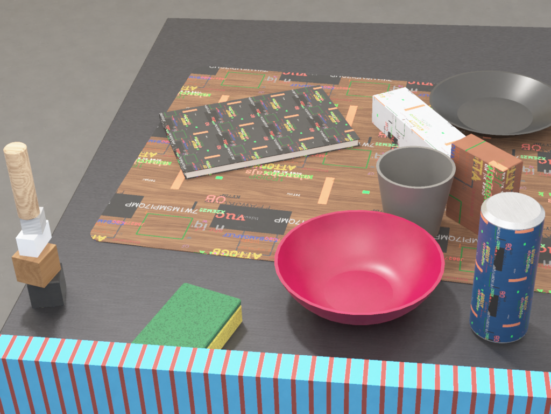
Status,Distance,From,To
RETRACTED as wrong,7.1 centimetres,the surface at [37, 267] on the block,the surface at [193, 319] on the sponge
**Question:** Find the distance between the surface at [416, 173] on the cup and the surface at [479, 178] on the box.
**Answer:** About 7.5 centimetres

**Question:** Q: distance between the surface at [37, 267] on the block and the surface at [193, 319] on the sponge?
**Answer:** About 15.6 centimetres

